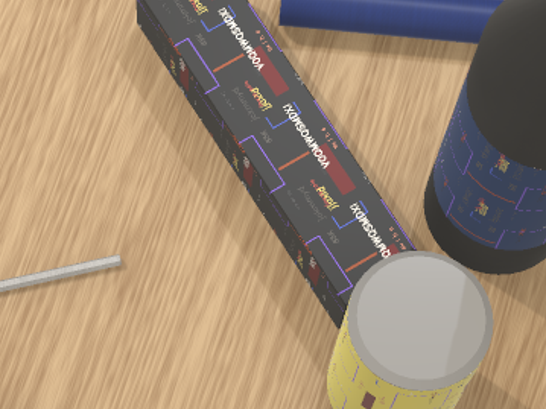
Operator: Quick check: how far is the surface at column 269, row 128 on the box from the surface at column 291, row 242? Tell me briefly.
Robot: About 5.9 centimeters.
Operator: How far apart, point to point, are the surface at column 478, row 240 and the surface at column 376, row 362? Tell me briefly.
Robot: Around 13.2 centimeters.
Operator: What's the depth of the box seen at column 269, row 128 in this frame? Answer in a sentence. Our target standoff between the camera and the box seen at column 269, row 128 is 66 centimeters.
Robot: The depth is 98 centimeters.
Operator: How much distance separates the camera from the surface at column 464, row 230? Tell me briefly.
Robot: Close to 96.3 centimeters.
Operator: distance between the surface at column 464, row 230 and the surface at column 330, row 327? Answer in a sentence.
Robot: The distance is about 8.7 centimeters.
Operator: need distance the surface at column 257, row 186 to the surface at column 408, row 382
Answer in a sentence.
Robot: It's about 17 centimeters.
